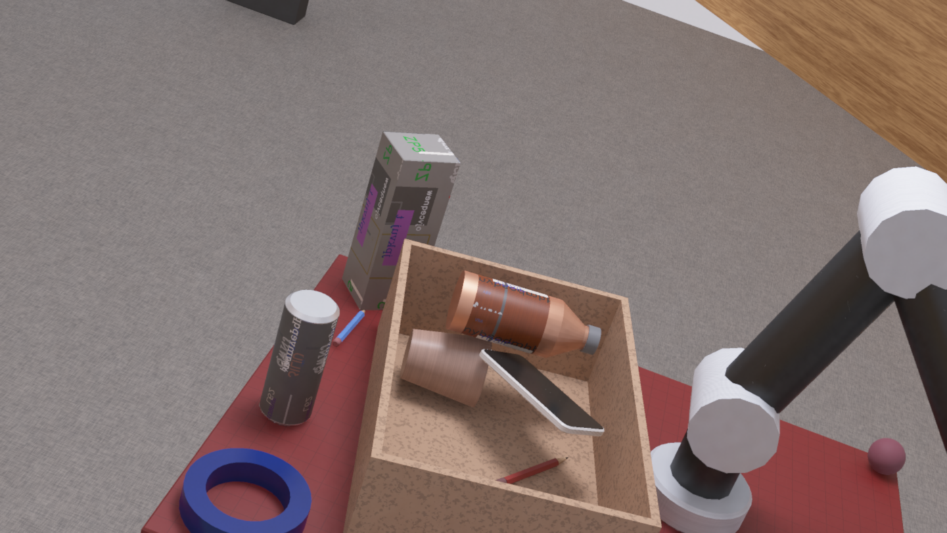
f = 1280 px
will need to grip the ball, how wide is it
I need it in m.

Something like 0.04 meters.

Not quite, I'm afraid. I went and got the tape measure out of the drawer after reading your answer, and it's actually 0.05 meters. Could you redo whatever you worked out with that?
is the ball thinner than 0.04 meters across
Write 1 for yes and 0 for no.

0

